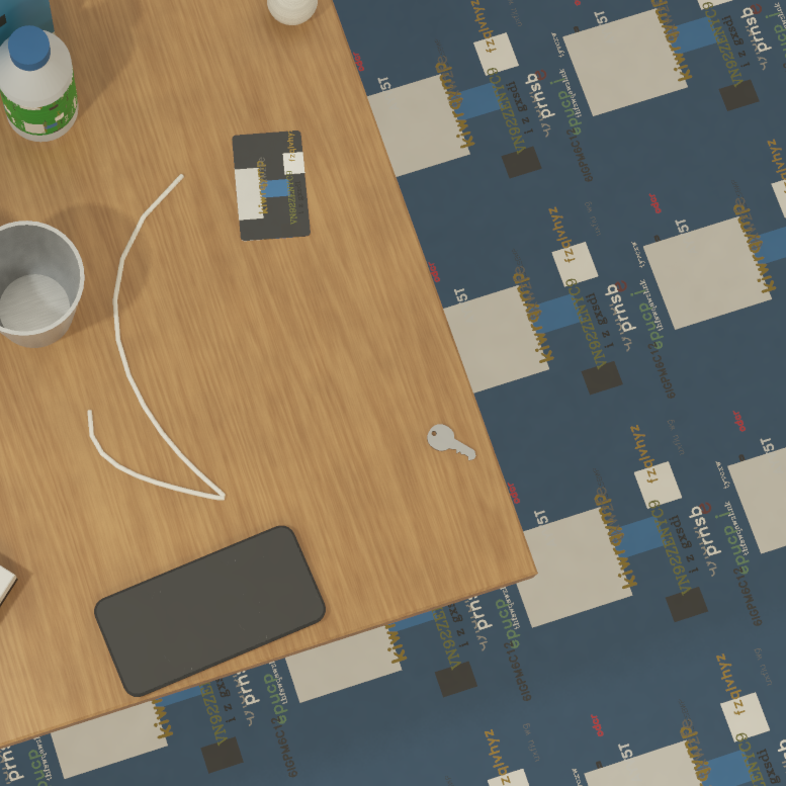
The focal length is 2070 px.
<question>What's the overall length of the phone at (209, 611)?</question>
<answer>0.16m</answer>
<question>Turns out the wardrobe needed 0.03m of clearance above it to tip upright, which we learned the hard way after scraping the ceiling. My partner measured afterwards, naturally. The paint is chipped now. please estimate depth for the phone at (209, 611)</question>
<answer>1.52m</answer>
